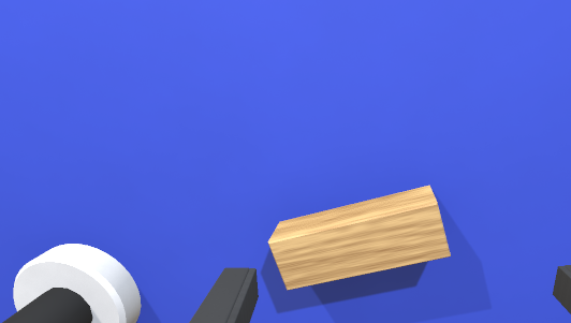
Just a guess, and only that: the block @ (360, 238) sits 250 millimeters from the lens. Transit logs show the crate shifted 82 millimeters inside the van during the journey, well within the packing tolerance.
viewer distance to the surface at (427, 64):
188 millimeters
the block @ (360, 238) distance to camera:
200 millimeters
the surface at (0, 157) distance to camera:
284 millimeters
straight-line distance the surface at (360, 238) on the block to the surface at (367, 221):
12 millimeters
